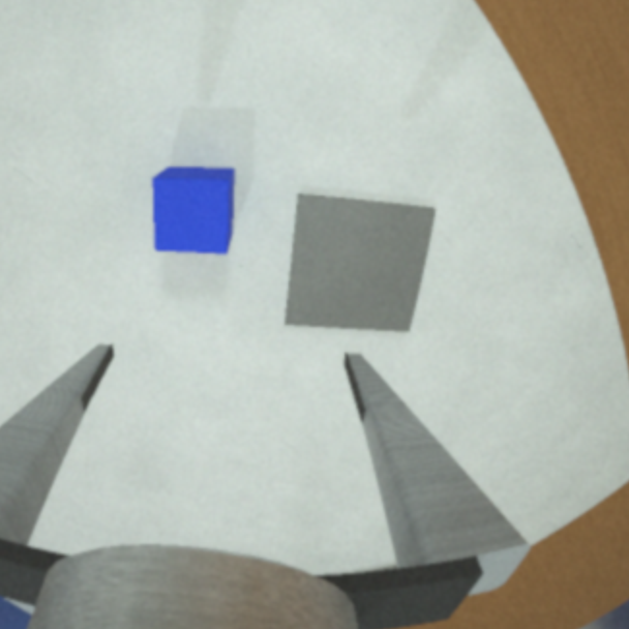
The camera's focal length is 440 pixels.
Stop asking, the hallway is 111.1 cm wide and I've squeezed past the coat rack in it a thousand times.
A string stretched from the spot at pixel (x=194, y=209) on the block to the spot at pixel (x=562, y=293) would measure 27.4 cm.
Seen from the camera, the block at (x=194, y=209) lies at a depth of 21.4 cm.
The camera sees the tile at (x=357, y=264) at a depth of 27.3 cm.
